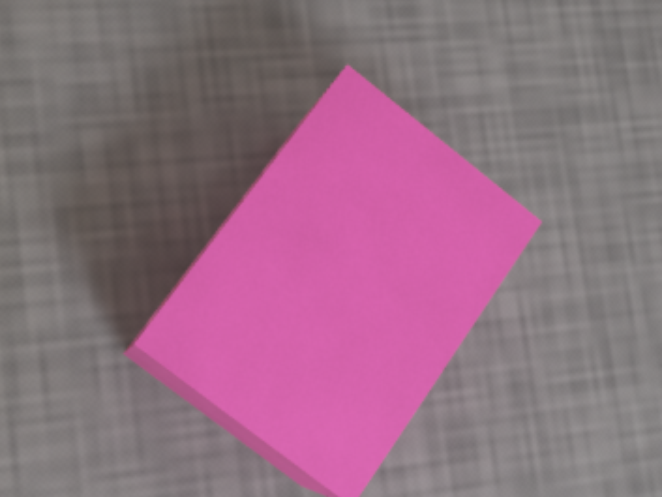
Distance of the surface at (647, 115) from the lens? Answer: 0.27 metres.
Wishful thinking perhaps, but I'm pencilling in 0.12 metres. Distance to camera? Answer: 0.27 metres.
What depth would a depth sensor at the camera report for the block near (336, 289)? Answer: 0.192 metres.
